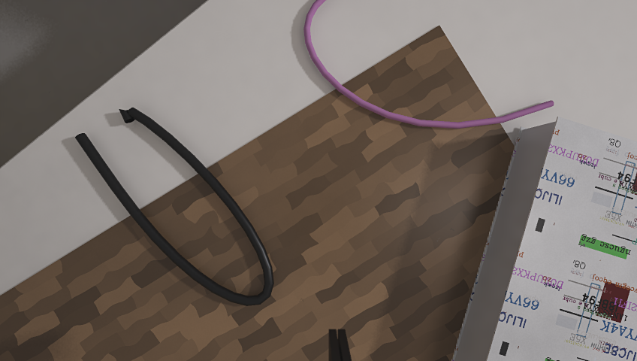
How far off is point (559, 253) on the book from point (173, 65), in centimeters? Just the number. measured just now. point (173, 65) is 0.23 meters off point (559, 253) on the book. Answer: 23
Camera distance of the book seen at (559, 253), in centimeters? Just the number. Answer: 16
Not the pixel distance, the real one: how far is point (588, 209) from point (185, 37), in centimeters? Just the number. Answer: 23.5
